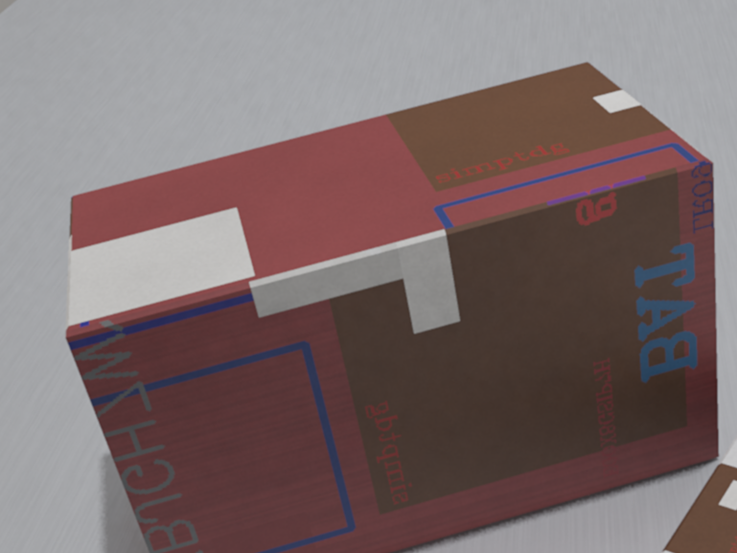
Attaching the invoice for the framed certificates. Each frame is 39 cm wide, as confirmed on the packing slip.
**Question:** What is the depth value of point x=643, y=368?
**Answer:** ~23.2 cm

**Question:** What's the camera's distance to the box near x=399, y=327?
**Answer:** ~21.4 cm

